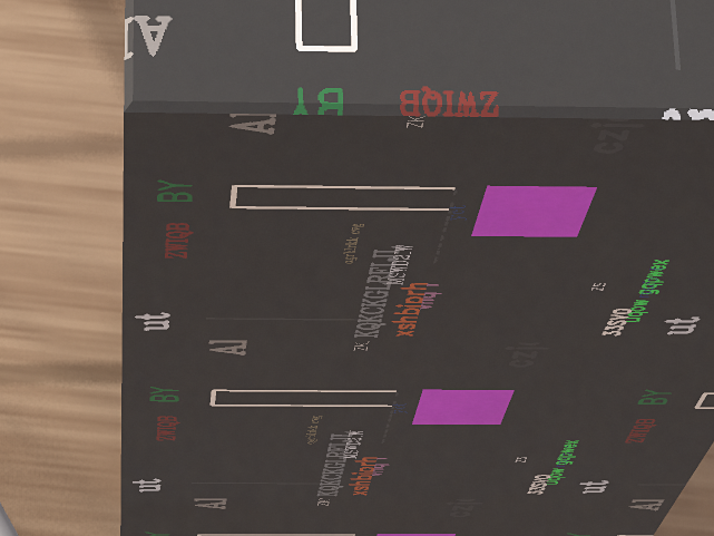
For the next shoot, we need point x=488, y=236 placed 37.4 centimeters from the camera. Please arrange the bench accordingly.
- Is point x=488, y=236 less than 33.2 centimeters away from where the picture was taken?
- Yes
